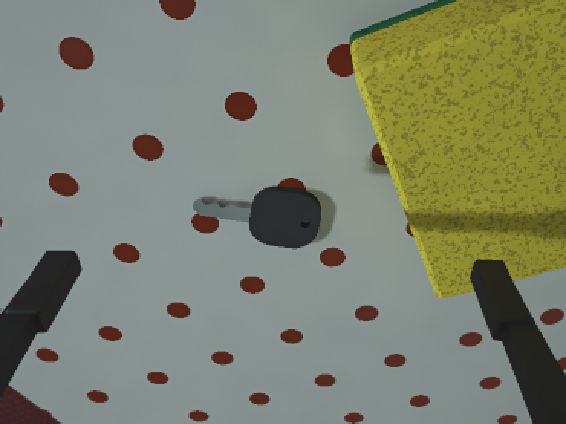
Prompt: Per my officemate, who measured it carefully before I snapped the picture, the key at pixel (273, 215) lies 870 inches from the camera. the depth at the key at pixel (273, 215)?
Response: 870 inches can't be right. It looks like about 7.6 inches.

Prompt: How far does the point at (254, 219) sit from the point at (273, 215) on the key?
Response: Roughly 0.3 inches in a straight line.

